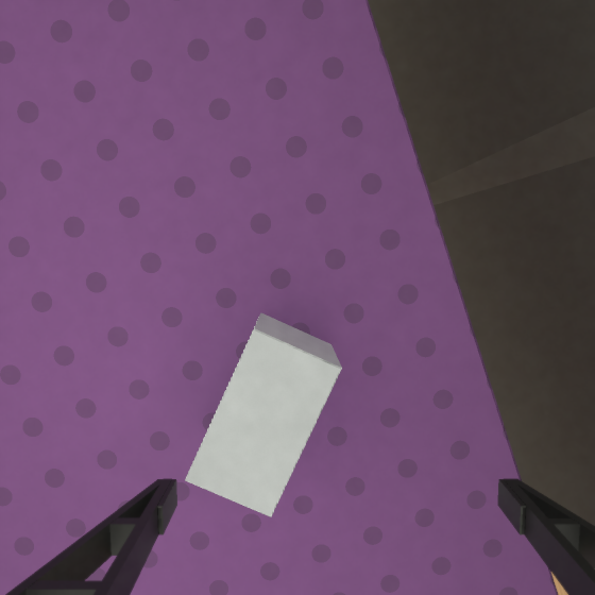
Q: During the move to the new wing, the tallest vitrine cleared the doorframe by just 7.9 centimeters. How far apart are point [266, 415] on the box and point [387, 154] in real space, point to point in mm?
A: The distance is about 180 mm.
